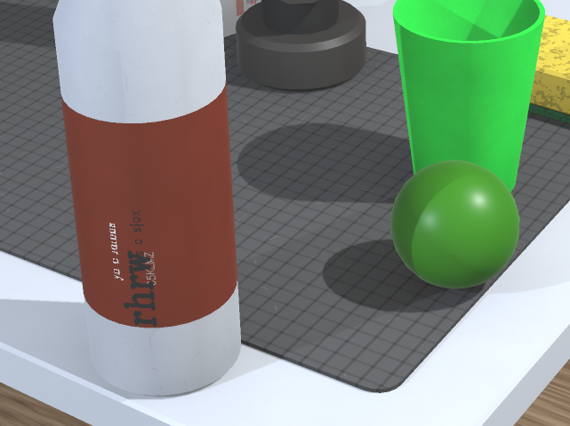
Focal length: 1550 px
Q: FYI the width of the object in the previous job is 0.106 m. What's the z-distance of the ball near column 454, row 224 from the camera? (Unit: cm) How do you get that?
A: Real span ≈ 6.5 cm
Opposite edges: (390, 224), (518, 224)
Apparent span = 518 − 390 = 128 px
Distance = focal length × real span ÷ apparent span = 1550 × 6.5 ÷ 128 = 78.7 cm
